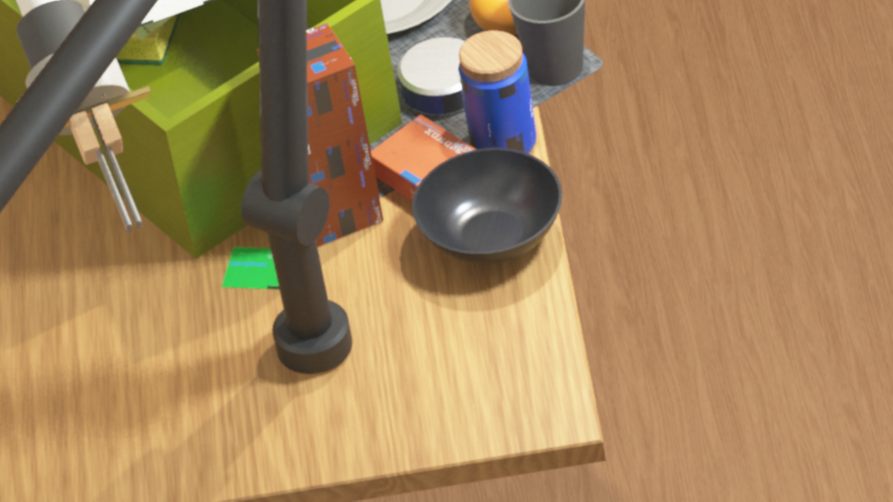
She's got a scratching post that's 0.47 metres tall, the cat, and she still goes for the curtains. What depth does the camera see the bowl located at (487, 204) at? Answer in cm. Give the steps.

Real size: about 14.1 cm
Opposite edges: (412, 205), (560, 205)
Size in pixels = 560 - 412 = 148 px
Focal length: about 3600 px
Distance = focal length * real size / size in pixels = 3600 * 14.1 / 148 = 343.0 cm
